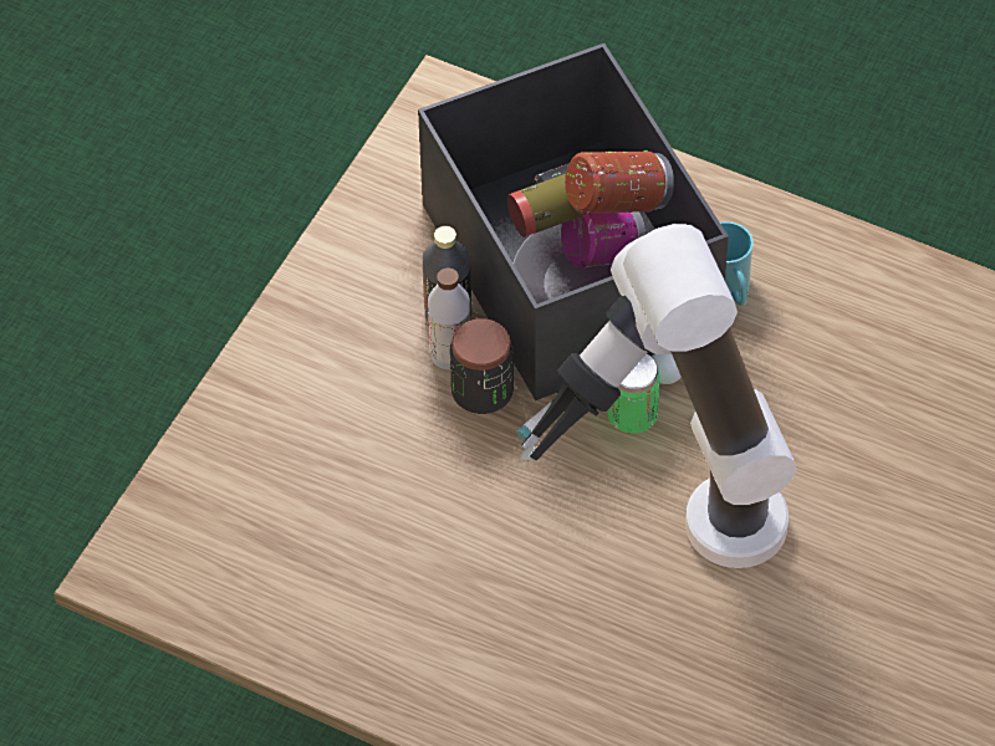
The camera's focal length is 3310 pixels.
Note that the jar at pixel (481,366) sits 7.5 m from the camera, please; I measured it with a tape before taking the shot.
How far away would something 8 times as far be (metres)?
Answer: 60 m
